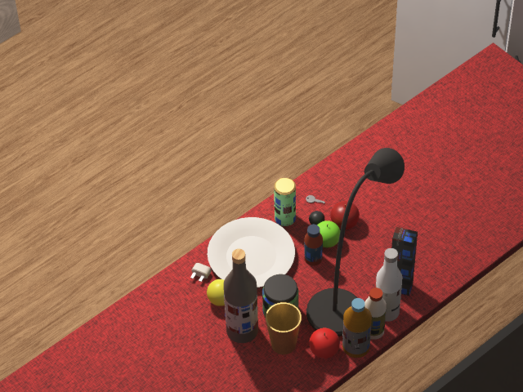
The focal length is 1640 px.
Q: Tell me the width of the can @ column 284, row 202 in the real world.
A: 0.05 m
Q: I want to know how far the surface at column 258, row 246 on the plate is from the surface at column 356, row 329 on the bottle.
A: 0.41 m
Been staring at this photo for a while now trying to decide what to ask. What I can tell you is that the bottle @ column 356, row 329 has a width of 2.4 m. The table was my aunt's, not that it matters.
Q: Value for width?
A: I think there's been a mix-up: it looks like 0.06 m, not 2.4 m.
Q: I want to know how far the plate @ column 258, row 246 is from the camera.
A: 4.03 m
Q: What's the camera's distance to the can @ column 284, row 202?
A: 3.99 m
